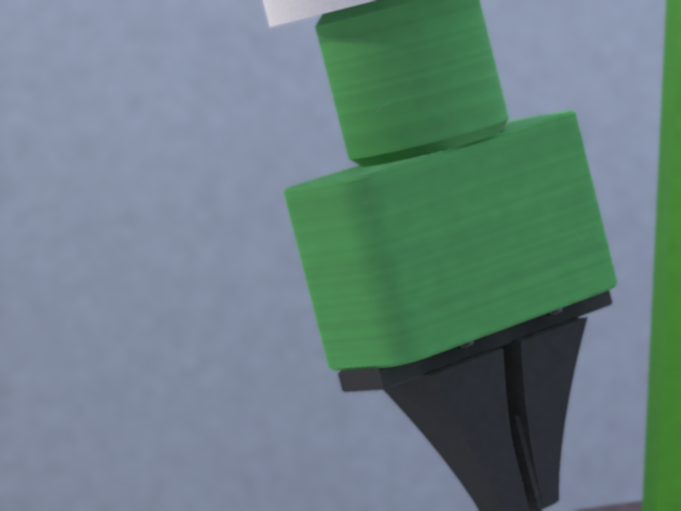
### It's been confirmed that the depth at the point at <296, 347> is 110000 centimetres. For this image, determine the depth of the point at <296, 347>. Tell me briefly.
110000 centimetres can't be right. It looks like about 421.1 centimetres.

